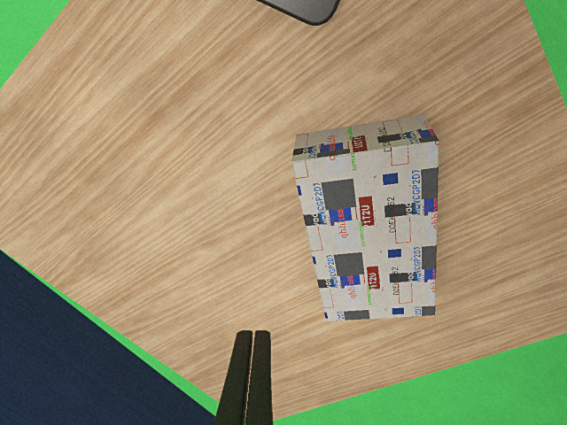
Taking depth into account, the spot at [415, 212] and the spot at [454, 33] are 3.6 inches apart.
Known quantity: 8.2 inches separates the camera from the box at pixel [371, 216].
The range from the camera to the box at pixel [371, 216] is 8.2 inches.
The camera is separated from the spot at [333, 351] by 13.4 inches.
